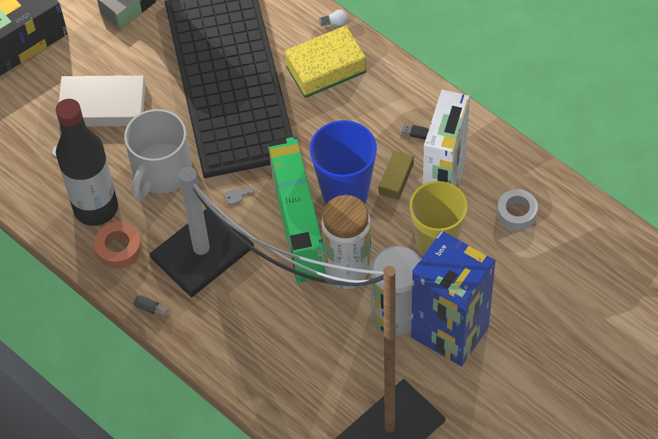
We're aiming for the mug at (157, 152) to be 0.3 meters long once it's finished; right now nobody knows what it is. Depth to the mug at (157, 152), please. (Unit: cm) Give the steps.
Actual size ≈ 11.2 cm
Edges: (152, 109), (164, 193)
Size in pixels = √((164 - 152)² + (193 - 109)²) = 85 px
Focal length ≈ 1750 px
Distance = focal length × actual size / size in pixels = 1750 × 11.2 / 85 = 230.6 cm
